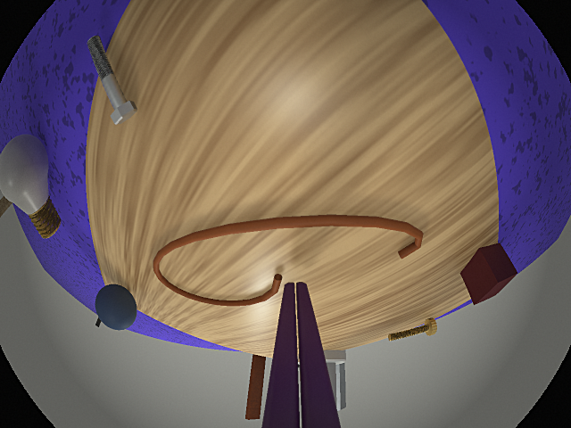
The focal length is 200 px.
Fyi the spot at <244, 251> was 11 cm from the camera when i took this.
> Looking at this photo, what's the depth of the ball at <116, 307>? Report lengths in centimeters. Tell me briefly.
It's 15.1 cm away.
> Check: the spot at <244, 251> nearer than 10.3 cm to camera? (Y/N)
N.
